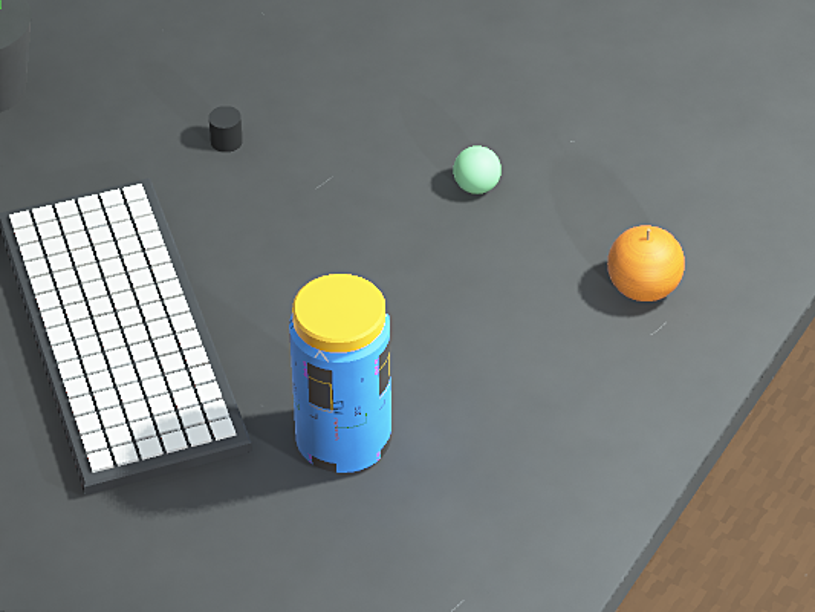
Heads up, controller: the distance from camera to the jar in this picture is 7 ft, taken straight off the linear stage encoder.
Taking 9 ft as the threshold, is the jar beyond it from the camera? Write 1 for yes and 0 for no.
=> 0
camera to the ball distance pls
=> The camera sees the ball at a depth of 8 ft.
